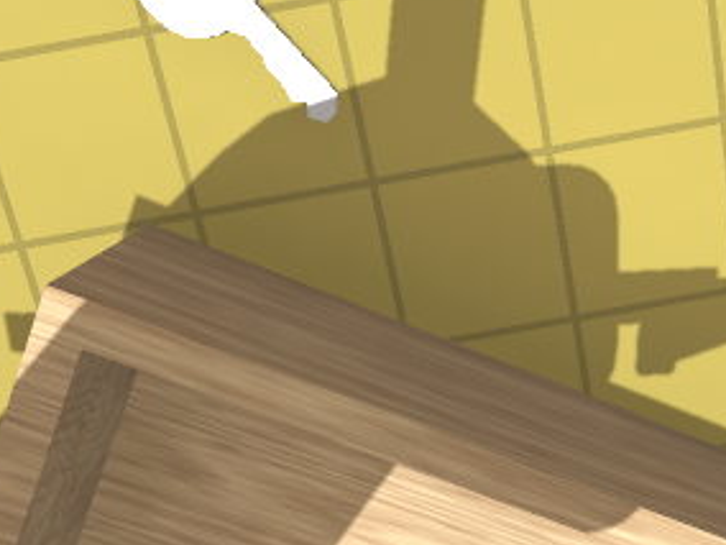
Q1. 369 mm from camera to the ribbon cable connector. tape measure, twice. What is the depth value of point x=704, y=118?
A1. 174 mm

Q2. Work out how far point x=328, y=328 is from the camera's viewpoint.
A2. 172 mm

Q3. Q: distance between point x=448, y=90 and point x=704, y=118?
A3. 52 mm

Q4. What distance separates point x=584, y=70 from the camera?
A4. 174 mm

